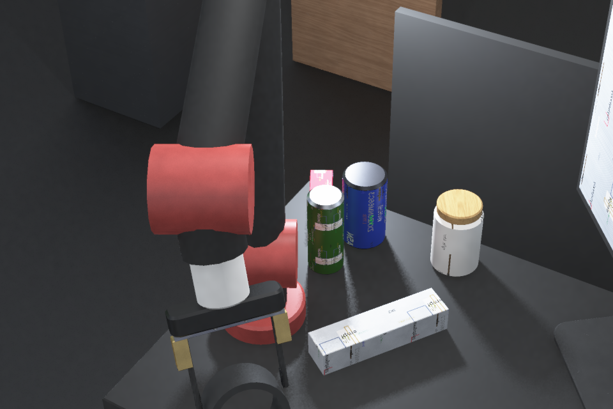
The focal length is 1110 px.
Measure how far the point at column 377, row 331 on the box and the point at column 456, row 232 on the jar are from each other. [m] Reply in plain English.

Around 0.19m.

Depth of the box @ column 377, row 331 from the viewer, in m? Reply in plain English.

It's about 1.5m away.

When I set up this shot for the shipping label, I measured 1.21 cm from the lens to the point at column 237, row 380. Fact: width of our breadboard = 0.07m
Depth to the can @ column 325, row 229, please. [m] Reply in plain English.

The camera is 1.58m from the can @ column 325, row 229.

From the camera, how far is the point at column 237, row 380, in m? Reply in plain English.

About 1.21m, going by the photo. Is 1.21 cm a typo?

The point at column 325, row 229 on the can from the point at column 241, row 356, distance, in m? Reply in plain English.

Close to 0.22m.

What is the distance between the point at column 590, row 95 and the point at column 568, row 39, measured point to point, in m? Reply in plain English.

Close to 1.71m.

